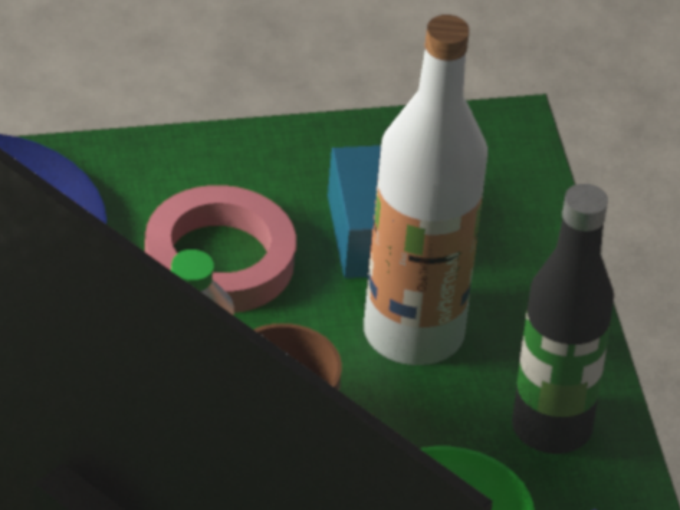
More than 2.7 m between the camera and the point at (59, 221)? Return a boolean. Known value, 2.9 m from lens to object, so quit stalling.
true
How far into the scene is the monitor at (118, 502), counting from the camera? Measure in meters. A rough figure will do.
approx. 3 m
